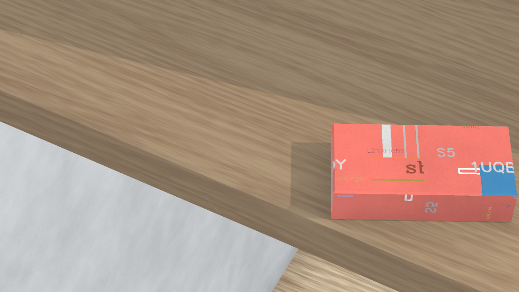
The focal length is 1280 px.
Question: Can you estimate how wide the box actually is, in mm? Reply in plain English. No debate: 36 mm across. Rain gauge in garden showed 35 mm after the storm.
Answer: The answer is 36 mm.

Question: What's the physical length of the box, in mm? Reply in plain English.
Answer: 67 mm.

